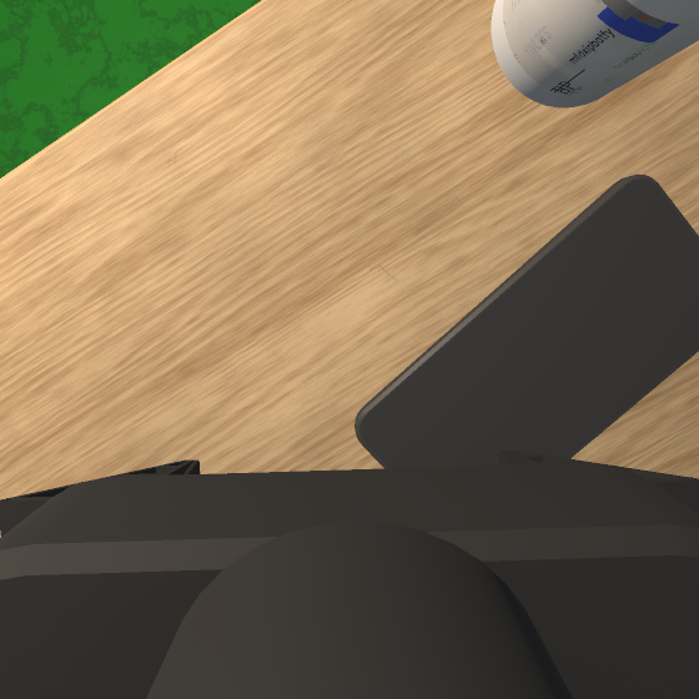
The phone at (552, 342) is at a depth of 22.3 cm.
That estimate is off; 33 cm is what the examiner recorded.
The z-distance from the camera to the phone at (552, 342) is 33 cm.
